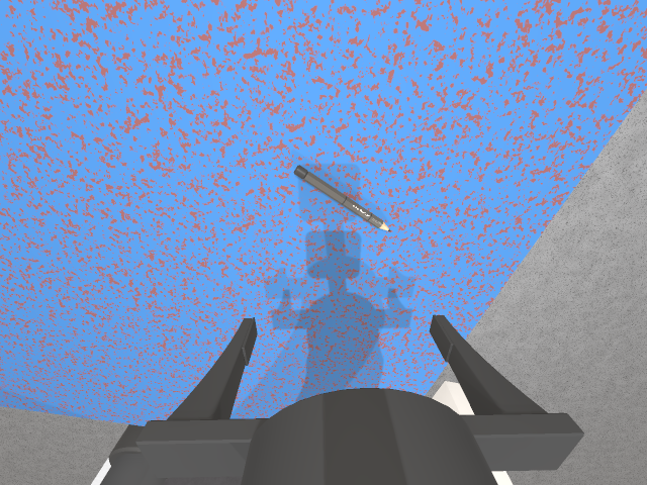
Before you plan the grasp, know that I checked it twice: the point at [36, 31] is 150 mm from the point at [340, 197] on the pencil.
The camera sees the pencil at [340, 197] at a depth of 130 mm.
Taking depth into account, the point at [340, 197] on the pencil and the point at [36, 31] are 150 mm apart.
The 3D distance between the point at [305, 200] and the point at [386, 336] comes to 121 mm.
